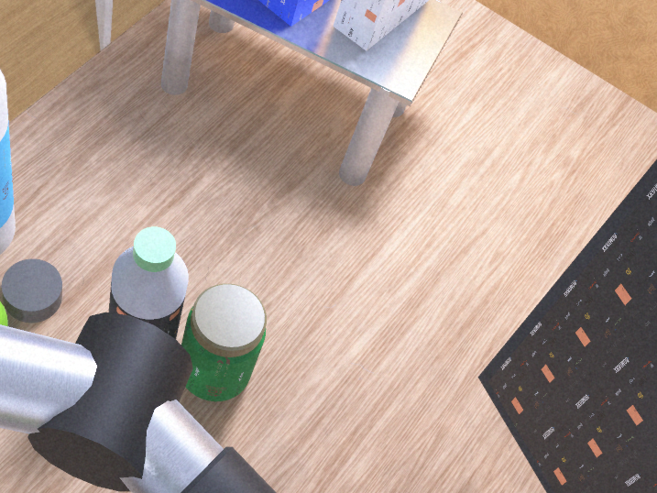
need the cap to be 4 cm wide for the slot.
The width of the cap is 5 cm.
